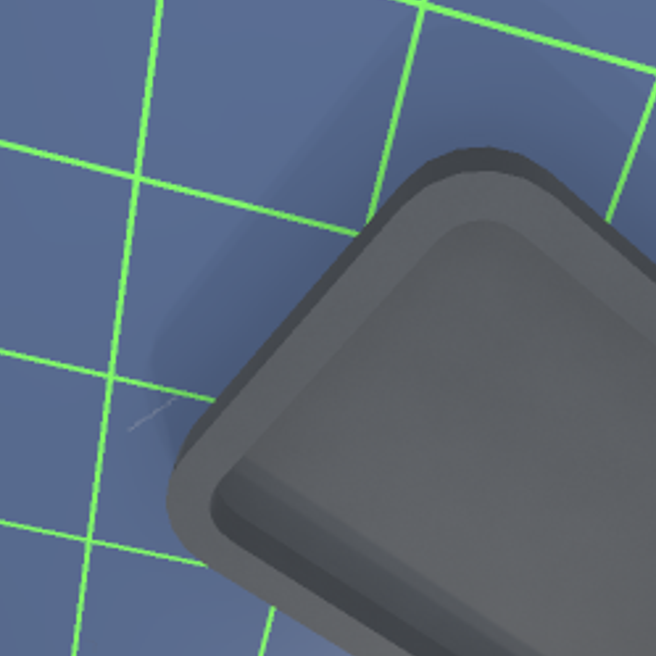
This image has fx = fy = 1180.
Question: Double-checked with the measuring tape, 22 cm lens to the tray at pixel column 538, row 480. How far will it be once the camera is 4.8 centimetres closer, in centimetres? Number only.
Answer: 17.2

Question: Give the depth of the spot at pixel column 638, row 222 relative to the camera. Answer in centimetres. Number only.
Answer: 19.9

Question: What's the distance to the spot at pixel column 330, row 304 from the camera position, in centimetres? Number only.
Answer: 19.8

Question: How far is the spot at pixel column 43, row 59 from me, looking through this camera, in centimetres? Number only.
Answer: 19.6

